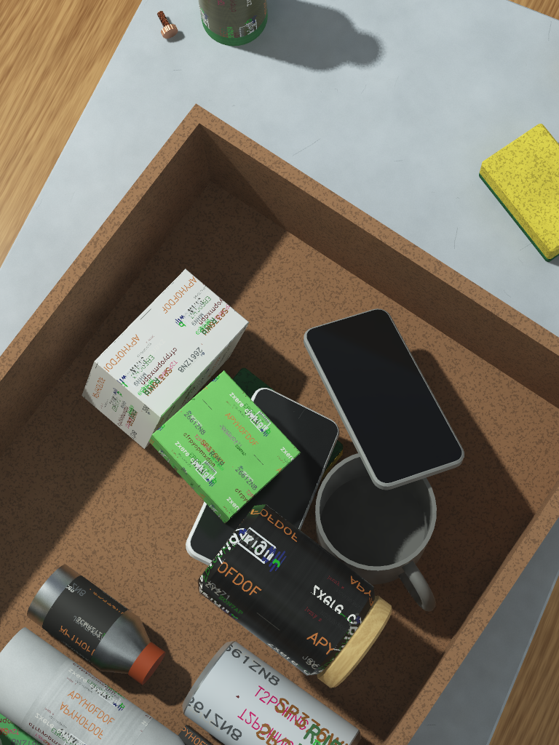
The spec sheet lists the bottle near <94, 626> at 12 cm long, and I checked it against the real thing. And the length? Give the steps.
True size = 12.0 cm, as given
No estimate is needed, so the answer is 12.0 cm.
